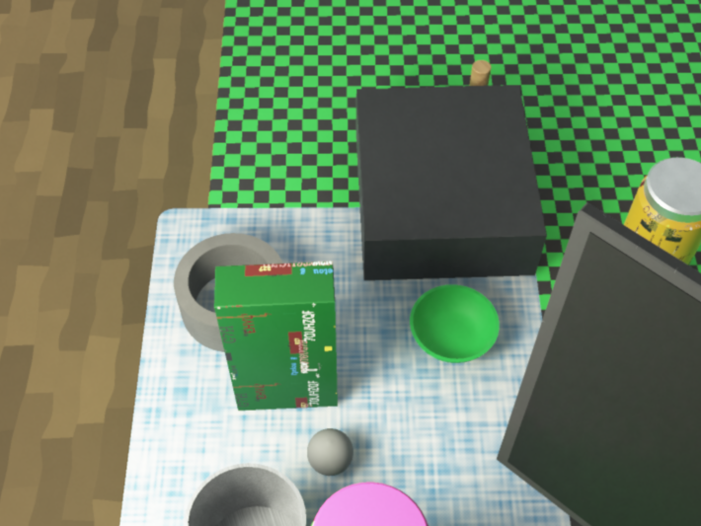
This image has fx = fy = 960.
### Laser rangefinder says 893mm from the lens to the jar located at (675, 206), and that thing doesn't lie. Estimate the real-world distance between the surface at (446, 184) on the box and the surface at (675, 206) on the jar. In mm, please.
222mm.

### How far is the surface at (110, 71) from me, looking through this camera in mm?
2258mm.

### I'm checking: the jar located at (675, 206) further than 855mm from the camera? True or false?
True.

